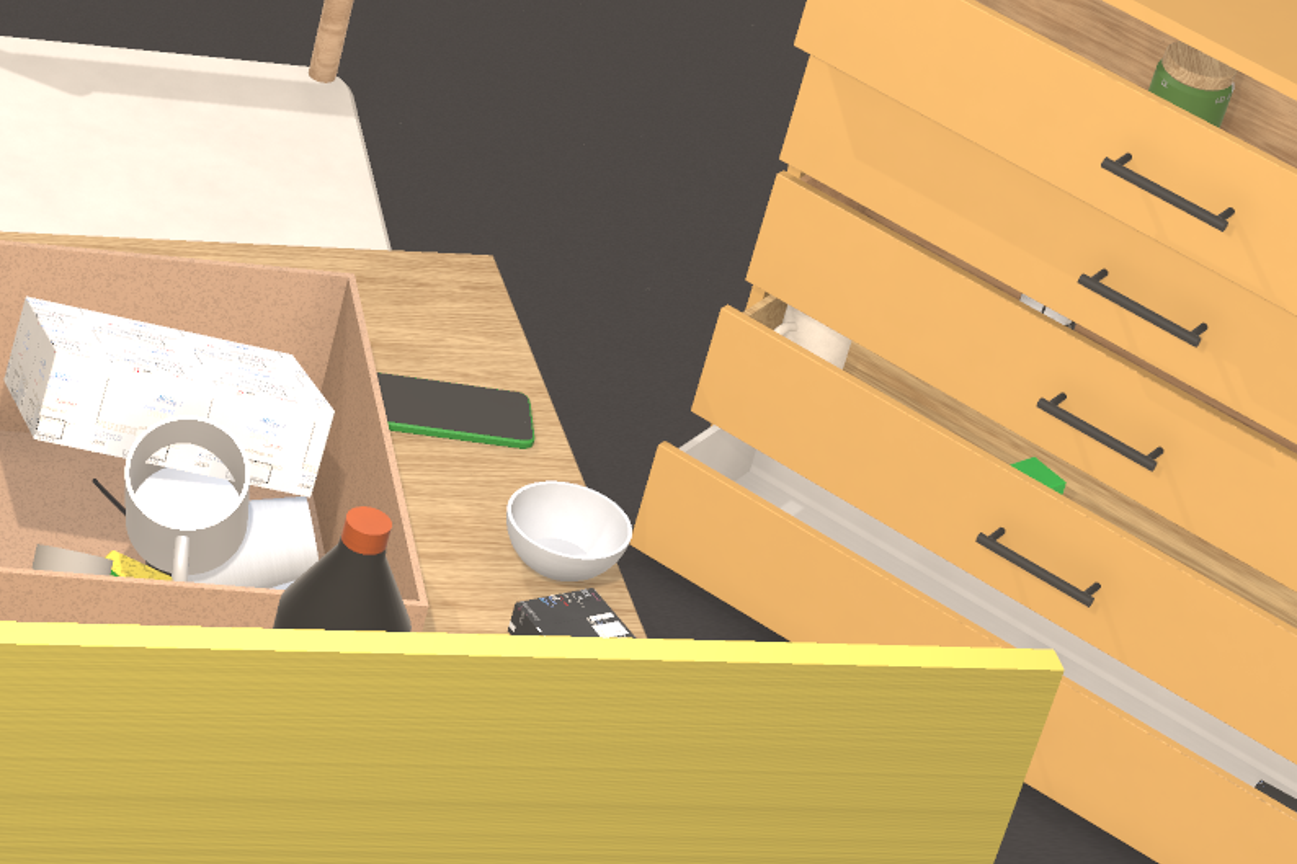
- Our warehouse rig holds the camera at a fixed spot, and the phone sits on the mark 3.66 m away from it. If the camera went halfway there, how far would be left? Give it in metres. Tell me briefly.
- That comes to 1.83 m.
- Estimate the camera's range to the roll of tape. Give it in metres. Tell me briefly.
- 3.21 m.
